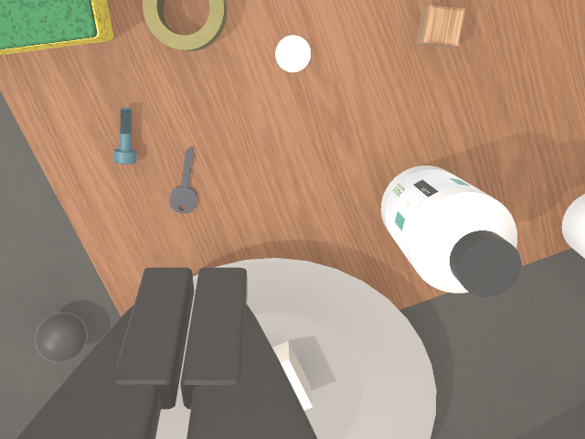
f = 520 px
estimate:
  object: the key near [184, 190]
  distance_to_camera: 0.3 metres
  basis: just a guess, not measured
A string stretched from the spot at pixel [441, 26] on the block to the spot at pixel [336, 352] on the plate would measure 0.235 metres.
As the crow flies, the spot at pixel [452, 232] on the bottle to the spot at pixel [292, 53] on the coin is 0.155 metres.
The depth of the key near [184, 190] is 0.357 metres.
